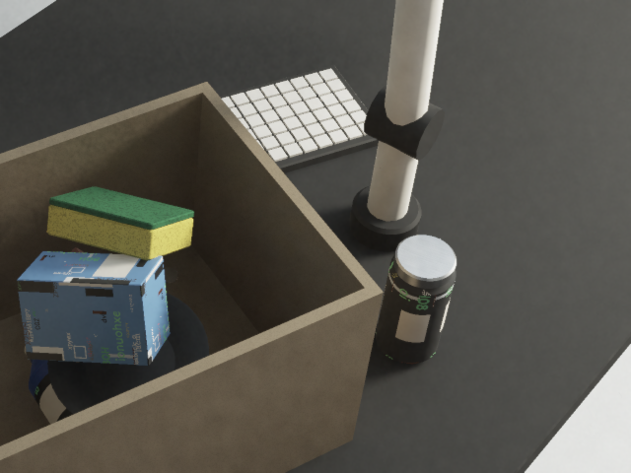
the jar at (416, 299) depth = 1.55 meters.
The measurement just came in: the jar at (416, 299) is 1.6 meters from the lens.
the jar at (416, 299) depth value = 1.6 meters.
